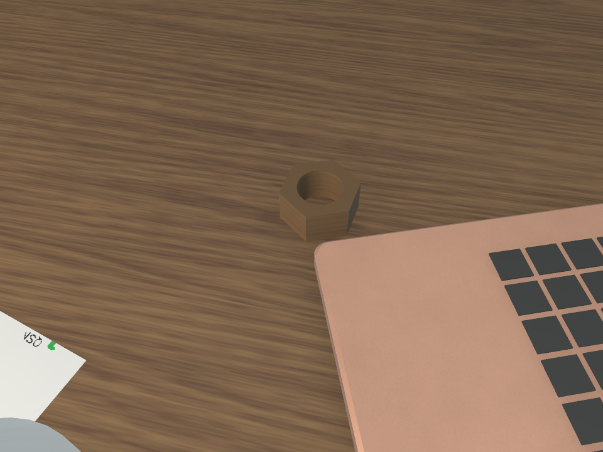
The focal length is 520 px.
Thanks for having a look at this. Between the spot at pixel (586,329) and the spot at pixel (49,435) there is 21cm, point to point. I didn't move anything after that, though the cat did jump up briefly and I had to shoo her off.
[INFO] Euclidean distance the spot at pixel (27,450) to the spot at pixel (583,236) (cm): 25
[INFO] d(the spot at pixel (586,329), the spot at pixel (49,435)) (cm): 21
